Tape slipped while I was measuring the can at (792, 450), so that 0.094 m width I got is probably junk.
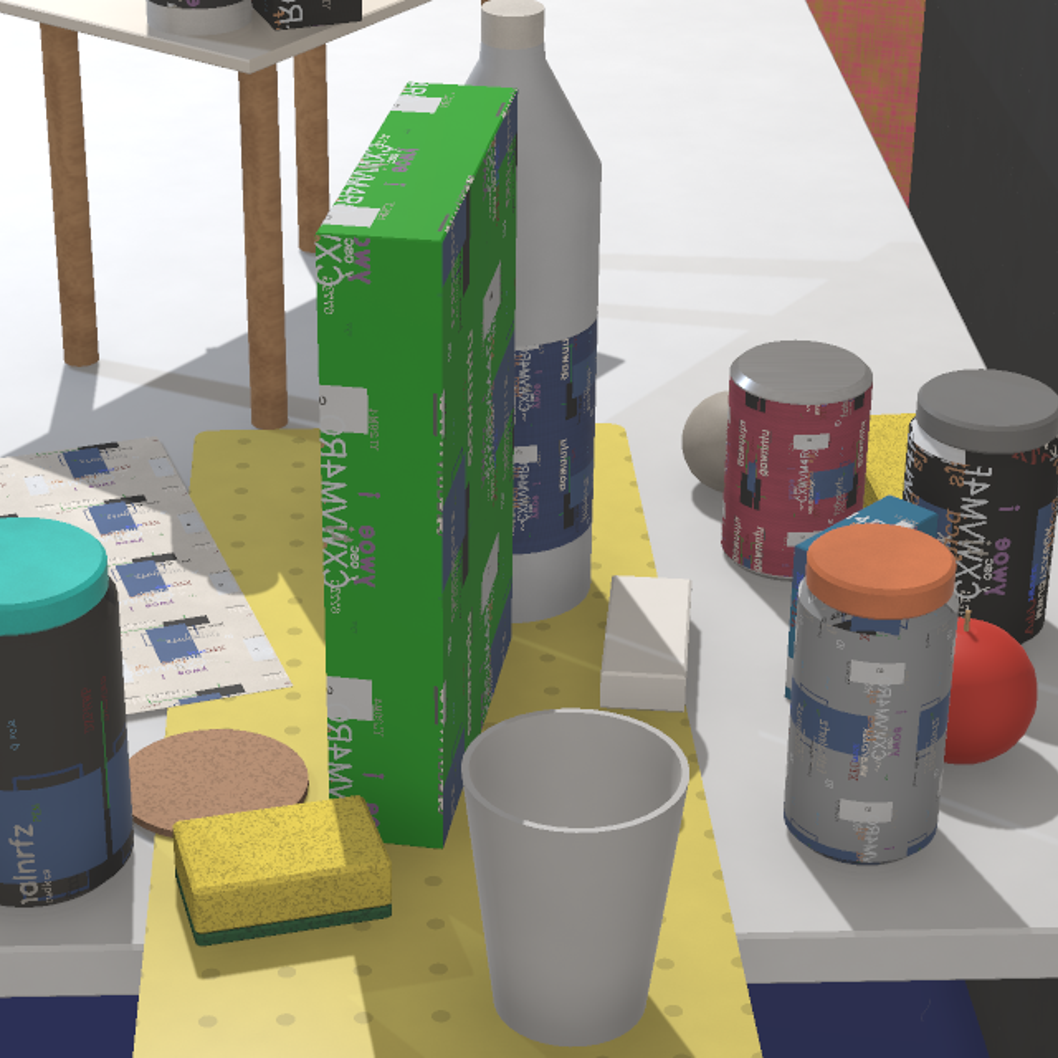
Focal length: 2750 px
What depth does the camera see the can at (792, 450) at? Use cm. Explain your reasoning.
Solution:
Physical span ≈ 7.2 cm
Edge pixels: (727, 457), (865, 464)
Apparent span = sqrt((865 - 727)^2 + (464 - 457)^2) = 138 px
Distance = focal length * physical span / apparent span = 2750 * 7.2 / 138 = 143.5 cm
